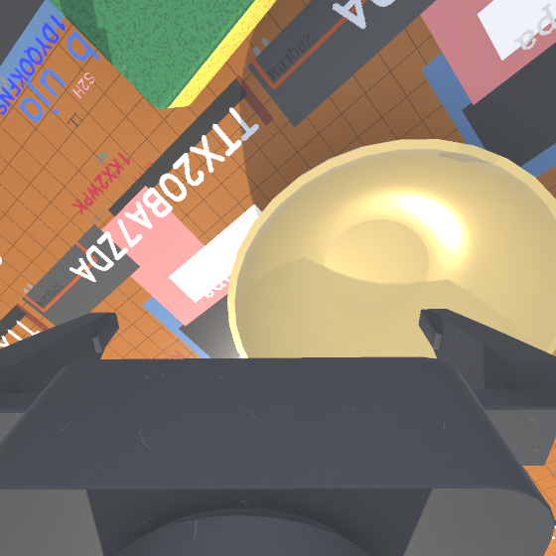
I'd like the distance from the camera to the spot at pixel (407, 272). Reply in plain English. I'd estimate 18.9 cm.
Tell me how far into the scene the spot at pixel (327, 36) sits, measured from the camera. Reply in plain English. 15 cm from the camera.
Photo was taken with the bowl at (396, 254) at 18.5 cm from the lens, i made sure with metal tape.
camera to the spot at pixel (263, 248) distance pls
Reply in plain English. The depth is 16.4 cm.
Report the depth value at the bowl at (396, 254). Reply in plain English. That's 18.5 cm.
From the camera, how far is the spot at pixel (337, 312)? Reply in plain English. The camera is 20.1 cm from the spot at pixel (337, 312).
